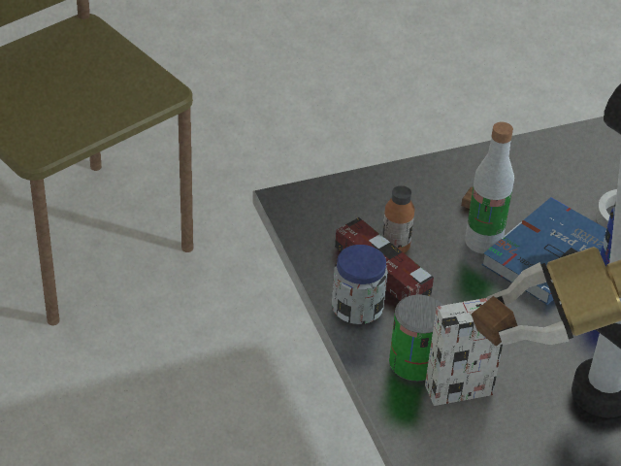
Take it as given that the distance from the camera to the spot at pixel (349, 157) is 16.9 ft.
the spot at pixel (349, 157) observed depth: 16.9 ft
